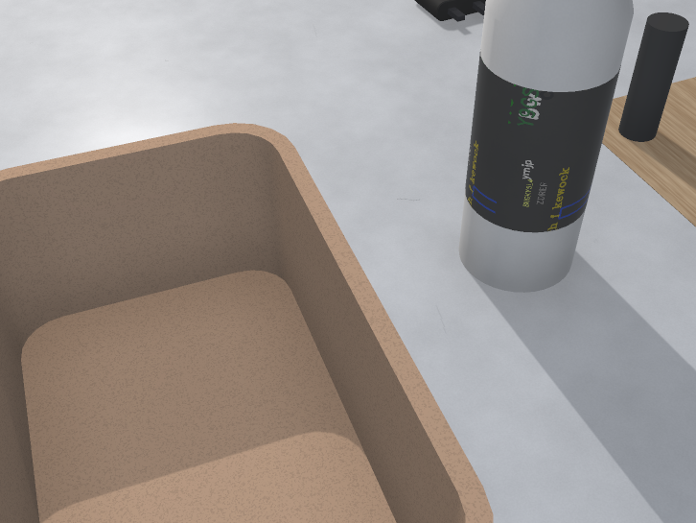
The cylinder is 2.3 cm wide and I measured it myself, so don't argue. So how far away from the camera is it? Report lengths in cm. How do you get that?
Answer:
Physical size ~ 2.3 cm (as stated)
Opposite edges: (634, 71), (672, 82)
Size in the image = sqrt((672 - 634)**2 + (82 - 71)**2) = 40 px
Focal length ~ 820 px
Distance = focal length * physical size / size in the image = 820 * 2.3 / 40 = 47.1 cm
